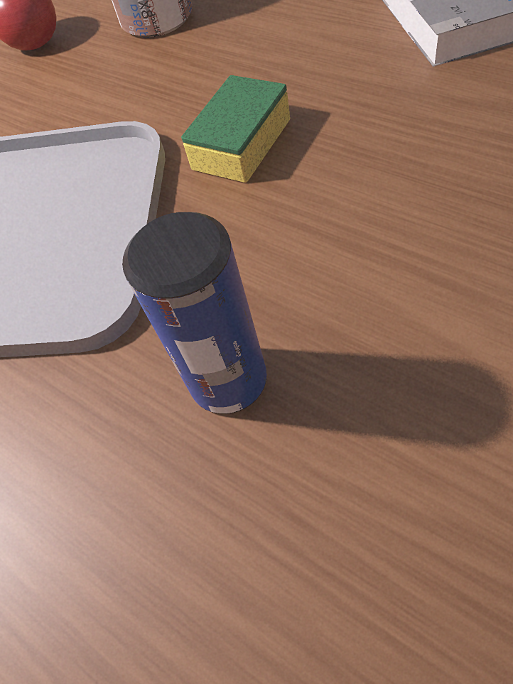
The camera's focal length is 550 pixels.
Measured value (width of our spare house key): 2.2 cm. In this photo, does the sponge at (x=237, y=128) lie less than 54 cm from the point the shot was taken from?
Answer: yes
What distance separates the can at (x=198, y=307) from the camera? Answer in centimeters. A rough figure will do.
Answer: Depth: 26 cm.
